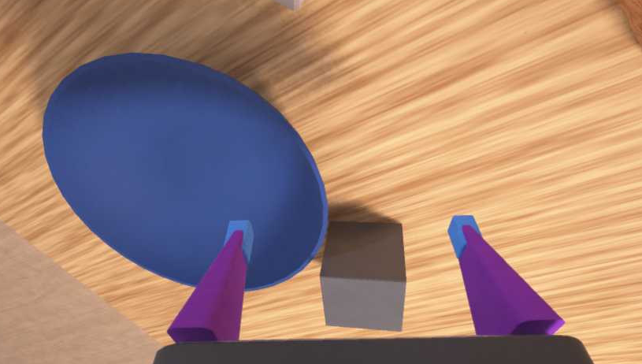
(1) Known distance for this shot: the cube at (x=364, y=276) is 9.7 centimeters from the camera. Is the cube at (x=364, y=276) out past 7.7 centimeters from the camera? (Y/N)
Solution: Y.
